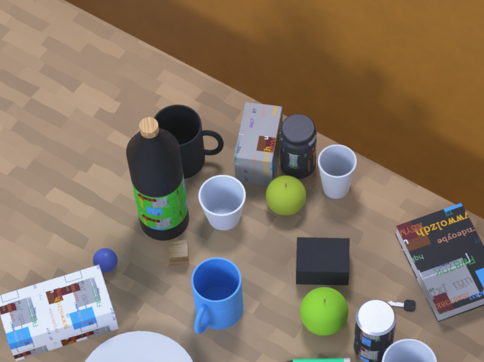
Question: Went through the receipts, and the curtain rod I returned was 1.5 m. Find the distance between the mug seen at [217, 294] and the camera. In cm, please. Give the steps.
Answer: Real size ~ 12.6 cm
Endpoints: (215, 257), (219, 328)
Apparent size = sqrt((219 - 215)**2 + (328 - 257)**2) = 71 px
Focal length ~ 1450 px
Distance = focal length * real size / apparent size = 1450 * 12.6 / 71 = 257.3 cm
